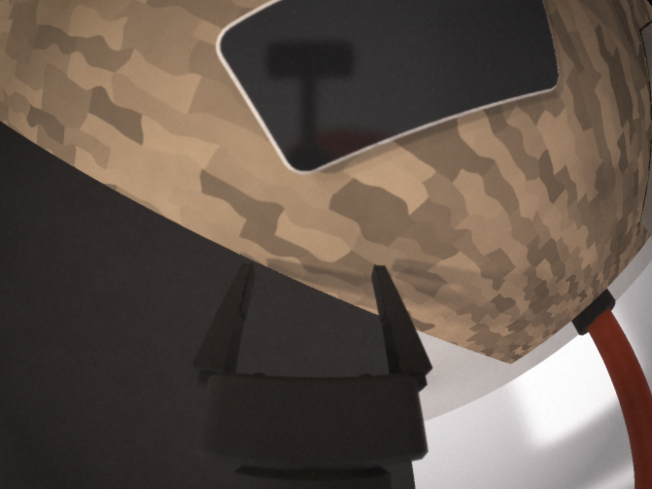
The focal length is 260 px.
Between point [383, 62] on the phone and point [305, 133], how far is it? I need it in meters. ~0.04 m.
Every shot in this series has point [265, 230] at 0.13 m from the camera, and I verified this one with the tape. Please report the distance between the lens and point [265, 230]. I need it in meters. 0.13 m.
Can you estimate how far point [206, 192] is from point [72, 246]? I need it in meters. ~0.361 m.
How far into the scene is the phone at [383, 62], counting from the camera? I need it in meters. ~0.075 m.
